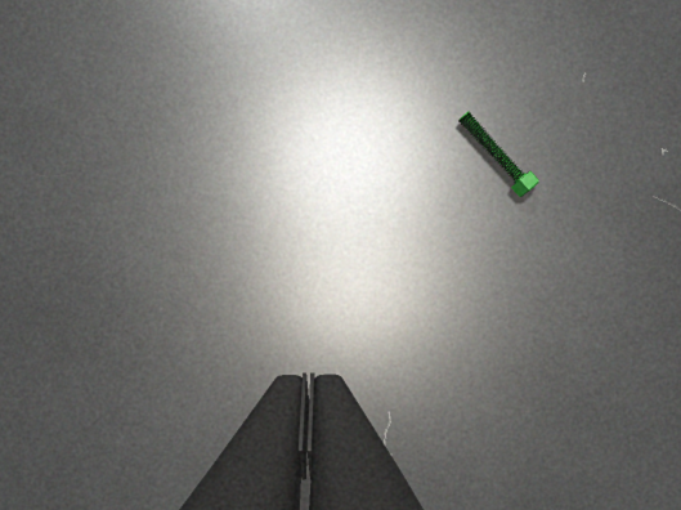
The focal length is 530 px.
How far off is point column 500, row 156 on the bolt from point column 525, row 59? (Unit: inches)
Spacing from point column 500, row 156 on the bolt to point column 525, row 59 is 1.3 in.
You said it's 1.3 in.
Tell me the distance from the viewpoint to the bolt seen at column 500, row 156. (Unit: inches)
6 in.
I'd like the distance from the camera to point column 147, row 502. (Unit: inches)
Depth: 5.6 in.
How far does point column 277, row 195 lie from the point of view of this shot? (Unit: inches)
It's 6.1 in away.
